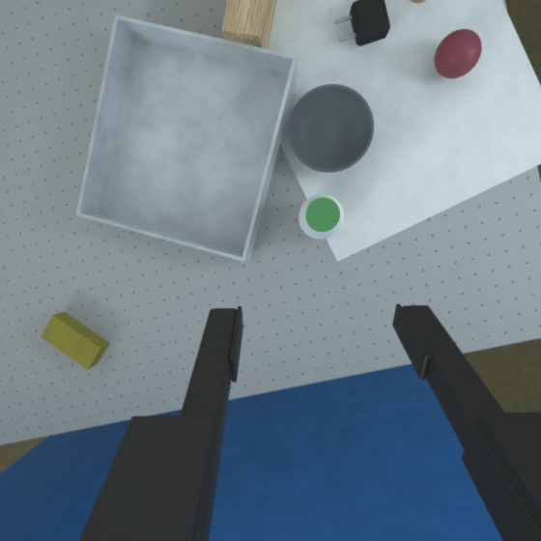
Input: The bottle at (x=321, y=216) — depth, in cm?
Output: about 29.6 centimetres
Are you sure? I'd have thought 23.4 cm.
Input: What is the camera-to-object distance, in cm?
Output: about 29.6 centimetres
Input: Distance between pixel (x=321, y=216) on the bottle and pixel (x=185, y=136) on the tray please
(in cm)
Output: about 21 centimetres
